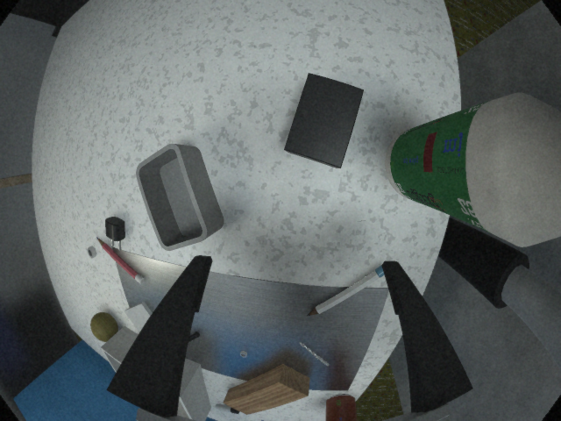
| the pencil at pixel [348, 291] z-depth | 0.2 m |
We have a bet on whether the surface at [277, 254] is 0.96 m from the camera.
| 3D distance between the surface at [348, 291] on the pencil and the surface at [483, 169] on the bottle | 0.18 m |
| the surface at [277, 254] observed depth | 0.21 m |
